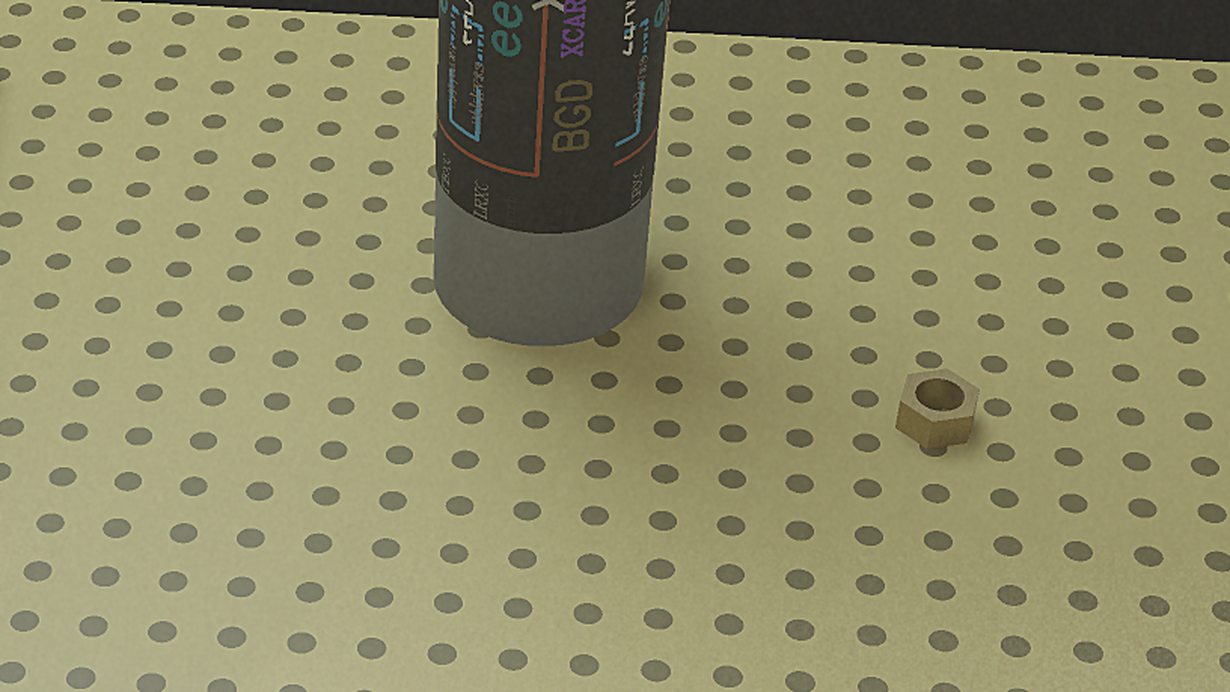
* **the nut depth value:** 75 cm.
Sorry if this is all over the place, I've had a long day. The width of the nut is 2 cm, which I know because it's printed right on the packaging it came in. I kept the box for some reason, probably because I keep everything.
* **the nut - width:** 2 cm.
